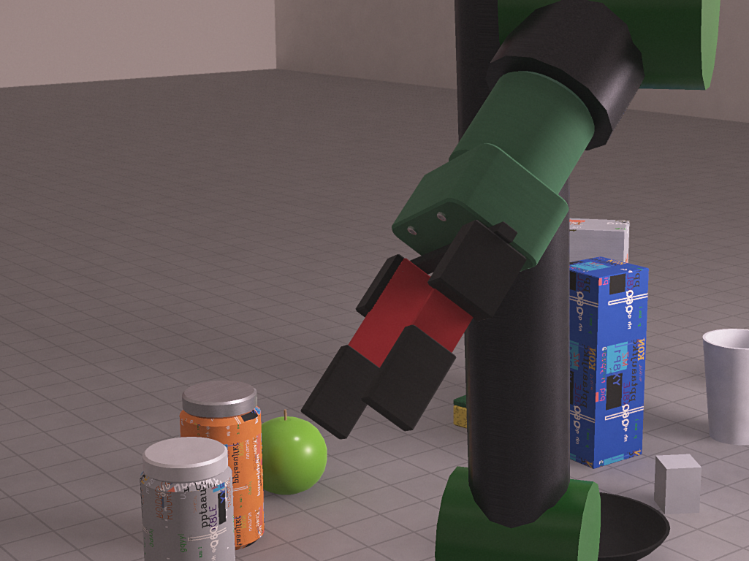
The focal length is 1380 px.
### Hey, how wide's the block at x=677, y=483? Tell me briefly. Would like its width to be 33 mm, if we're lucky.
The block at x=677, y=483 has a width of 42 mm.

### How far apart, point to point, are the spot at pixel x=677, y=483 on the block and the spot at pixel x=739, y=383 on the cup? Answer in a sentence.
From the spot at pixel x=677, y=483 on the block to the spot at pixel x=739, y=383 on the cup it is 203 mm.

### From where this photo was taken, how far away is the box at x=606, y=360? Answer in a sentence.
The distance from the camera to the box at x=606, y=360 is 1371 mm.

